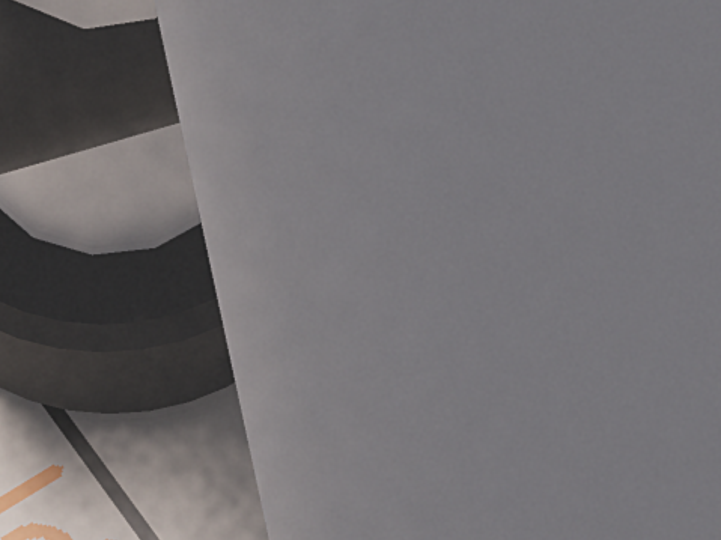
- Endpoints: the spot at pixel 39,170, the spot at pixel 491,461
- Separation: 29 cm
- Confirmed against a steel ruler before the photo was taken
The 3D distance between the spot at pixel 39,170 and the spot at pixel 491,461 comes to 29 cm.
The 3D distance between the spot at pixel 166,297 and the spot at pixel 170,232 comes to 1 cm.
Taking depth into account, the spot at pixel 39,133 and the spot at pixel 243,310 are 24.6 cm apart.
